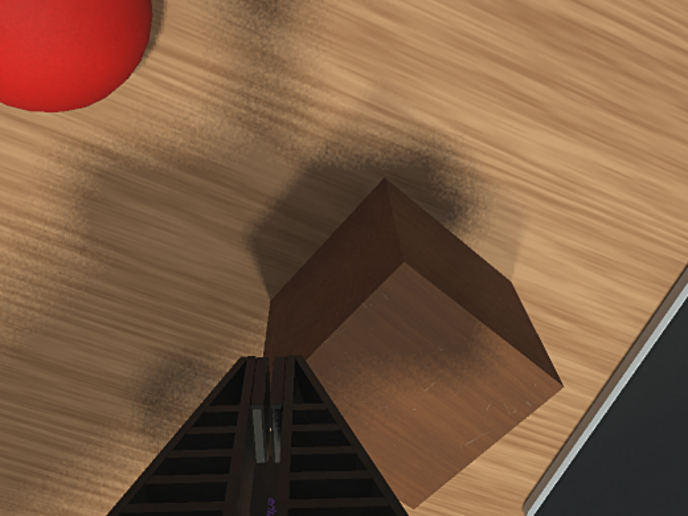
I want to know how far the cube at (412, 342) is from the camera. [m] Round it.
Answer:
0.19
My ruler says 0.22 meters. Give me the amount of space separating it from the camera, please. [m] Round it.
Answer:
0.22
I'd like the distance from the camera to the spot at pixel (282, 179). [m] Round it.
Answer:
0.27
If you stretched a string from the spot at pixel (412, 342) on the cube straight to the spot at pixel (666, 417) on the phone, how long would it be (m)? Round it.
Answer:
0.17
